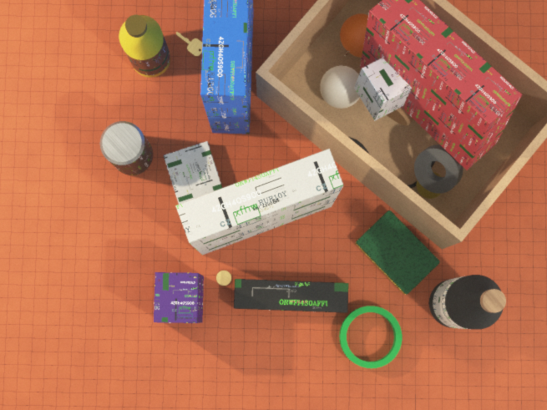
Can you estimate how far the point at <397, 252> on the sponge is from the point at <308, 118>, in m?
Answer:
0.27
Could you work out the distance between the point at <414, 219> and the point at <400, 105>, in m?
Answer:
0.18
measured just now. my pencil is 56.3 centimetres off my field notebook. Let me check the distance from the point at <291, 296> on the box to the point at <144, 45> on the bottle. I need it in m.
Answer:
0.44
